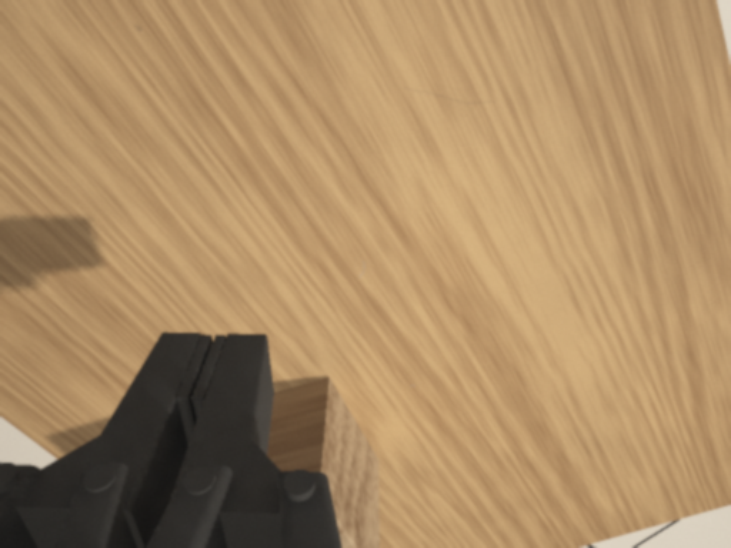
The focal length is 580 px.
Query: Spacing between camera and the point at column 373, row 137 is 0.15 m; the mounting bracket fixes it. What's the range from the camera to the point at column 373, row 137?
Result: 0.15 m
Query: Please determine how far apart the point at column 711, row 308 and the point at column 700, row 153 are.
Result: 0.055 m
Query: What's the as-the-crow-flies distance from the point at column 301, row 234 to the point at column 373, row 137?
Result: 0.036 m
